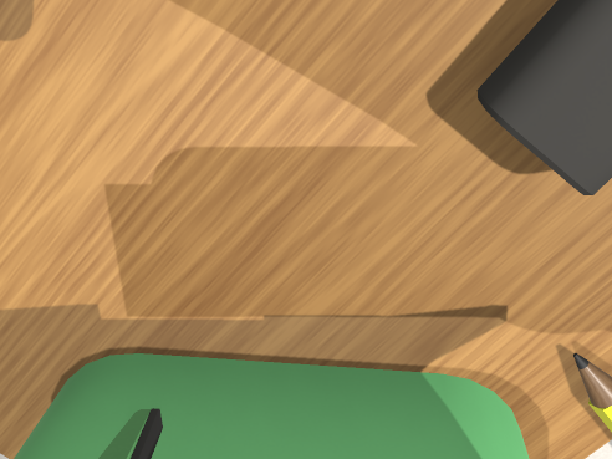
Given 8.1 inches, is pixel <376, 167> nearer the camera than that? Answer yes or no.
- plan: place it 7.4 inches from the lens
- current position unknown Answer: Yes.
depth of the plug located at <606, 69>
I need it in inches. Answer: 4.7
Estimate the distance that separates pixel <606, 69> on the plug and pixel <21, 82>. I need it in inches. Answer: 5.1
